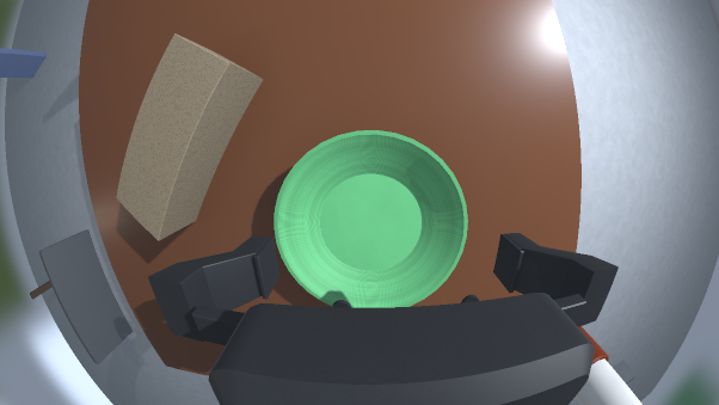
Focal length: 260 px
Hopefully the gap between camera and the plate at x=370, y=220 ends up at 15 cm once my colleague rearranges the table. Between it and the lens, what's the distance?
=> 20.2 cm
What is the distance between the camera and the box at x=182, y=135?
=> 14.1 cm
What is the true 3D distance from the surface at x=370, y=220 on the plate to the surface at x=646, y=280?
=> 216.2 cm
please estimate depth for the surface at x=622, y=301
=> 97.8 cm
